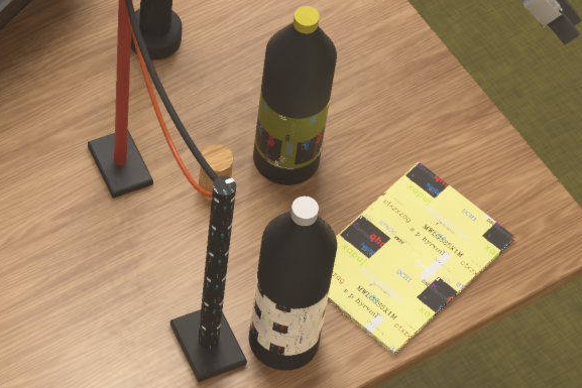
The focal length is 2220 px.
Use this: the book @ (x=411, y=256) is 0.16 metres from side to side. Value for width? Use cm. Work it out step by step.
Actual size ≈ 16.0 cm, as given
There's nothing to calculate: the width is 16.0 cm.
